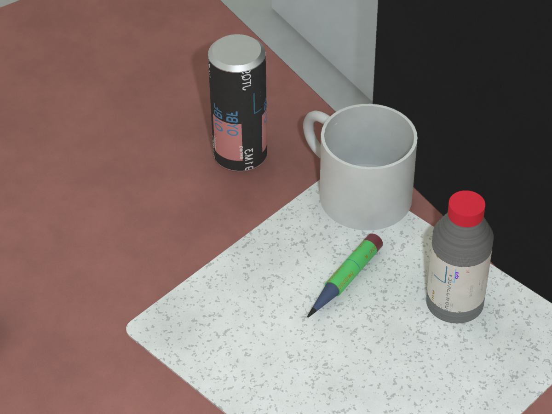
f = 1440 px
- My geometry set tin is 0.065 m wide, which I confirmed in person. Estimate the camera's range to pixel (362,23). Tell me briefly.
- It's roughly 2.69 m from the lens.
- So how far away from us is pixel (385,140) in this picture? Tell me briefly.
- It's about 1.37 m away.
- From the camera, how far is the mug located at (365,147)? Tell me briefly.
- Roughly 1.38 m.
